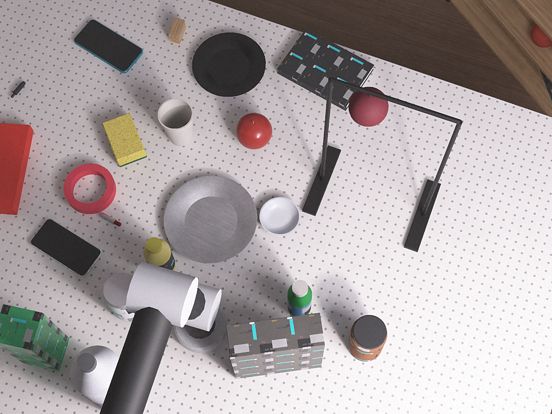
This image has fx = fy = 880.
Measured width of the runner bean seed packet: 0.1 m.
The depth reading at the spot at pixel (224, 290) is 1.79 m.
